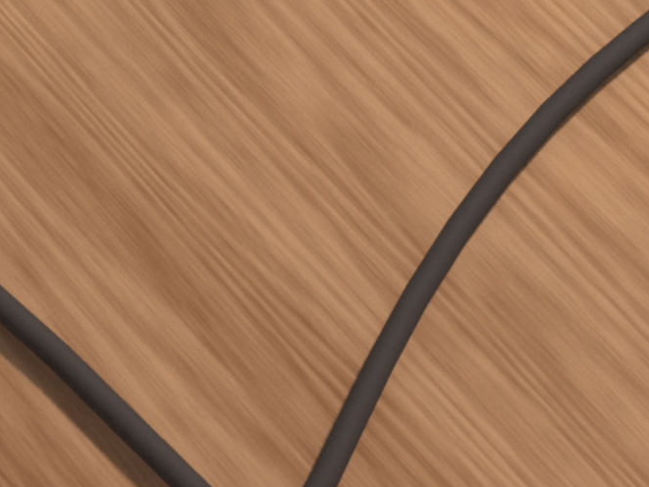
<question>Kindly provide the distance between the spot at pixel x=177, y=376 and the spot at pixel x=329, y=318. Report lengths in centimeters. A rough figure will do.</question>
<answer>Around 4 centimeters.</answer>
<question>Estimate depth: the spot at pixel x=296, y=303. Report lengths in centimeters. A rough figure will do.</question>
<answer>Around 42 centimeters.</answer>
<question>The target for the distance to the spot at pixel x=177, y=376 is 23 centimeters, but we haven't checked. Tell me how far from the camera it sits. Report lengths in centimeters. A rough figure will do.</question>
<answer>Around 41 centimeters.</answer>
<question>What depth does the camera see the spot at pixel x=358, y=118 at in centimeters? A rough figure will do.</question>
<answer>Around 44 centimeters.</answer>
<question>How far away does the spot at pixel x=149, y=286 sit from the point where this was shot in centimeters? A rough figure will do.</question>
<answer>Around 42 centimeters.</answer>
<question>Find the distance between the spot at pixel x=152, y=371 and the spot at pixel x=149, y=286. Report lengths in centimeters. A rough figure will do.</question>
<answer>Around 2 centimeters.</answer>
